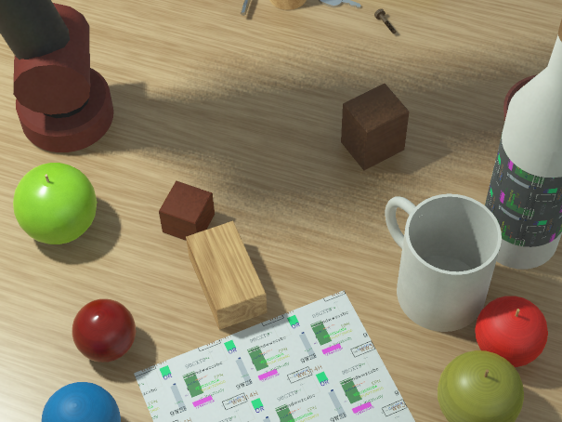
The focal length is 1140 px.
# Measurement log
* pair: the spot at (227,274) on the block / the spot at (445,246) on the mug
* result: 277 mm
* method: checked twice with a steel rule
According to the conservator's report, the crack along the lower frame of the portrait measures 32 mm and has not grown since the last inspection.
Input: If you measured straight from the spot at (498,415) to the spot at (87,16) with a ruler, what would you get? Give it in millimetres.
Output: ~855 mm
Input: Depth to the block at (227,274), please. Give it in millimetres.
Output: ~1387 mm
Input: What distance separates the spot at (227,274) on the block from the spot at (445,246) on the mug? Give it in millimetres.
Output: 277 mm
